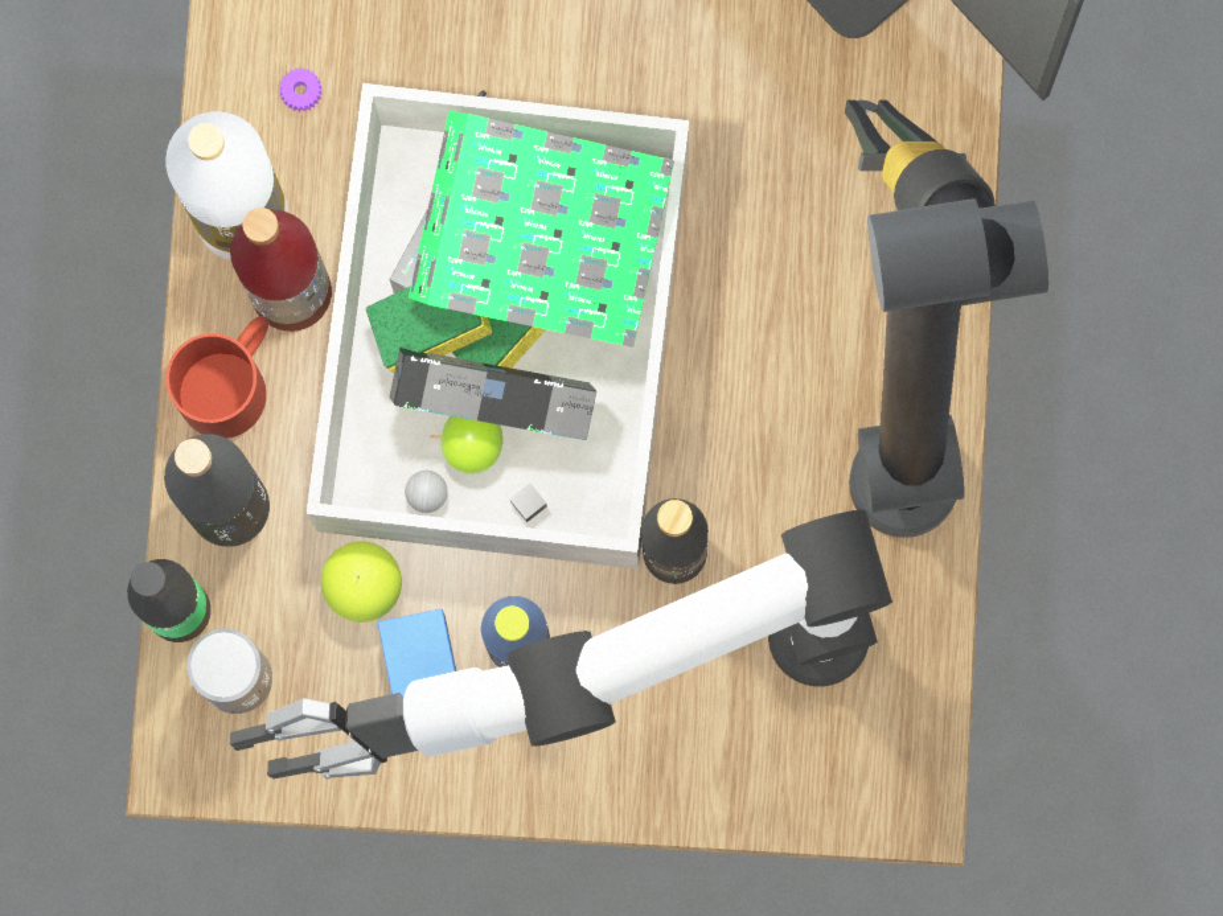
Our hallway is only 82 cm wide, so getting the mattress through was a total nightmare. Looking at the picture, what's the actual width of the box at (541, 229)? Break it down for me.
Distance from the camera ≈ 380.7 cm
Opposite edges: (429, 205), (654, 254)
Apparent size = sqrt((654 - 429)^2 + (254 - 205)^2) = 230 px
Focal length ≈ 4240 px
Real size = distance from the camera * apparent size / focal length = 380.7 * 230 / 4240 = 20.7 cm
